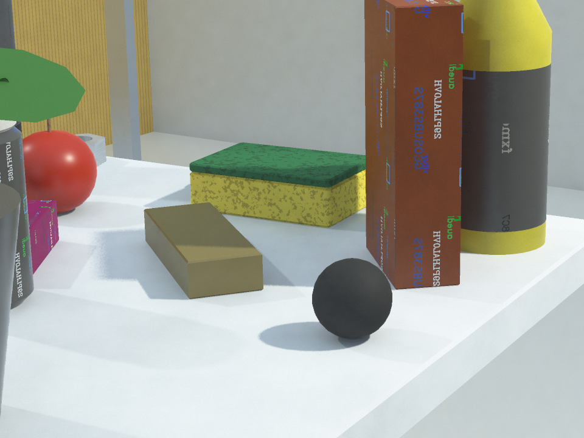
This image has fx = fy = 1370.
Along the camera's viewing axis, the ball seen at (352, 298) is 0.706 meters out.
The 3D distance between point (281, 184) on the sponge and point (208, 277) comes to 0.159 meters.
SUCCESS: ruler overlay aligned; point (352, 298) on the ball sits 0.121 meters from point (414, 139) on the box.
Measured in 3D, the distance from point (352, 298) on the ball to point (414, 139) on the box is 0.121 meters.
